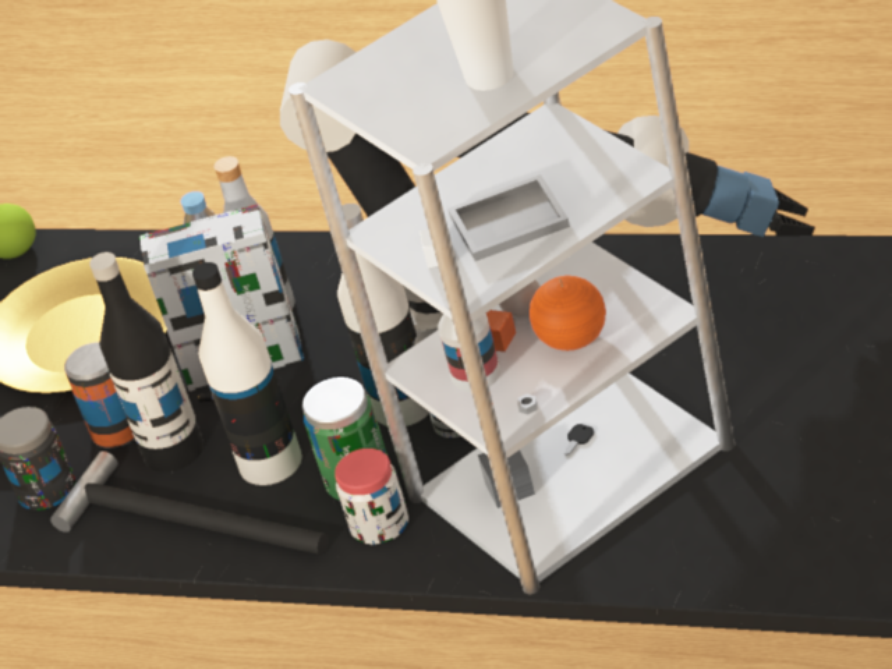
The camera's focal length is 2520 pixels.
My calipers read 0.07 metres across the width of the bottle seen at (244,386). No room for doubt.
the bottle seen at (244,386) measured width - 0.07 metres
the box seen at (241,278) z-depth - 2.84 metres
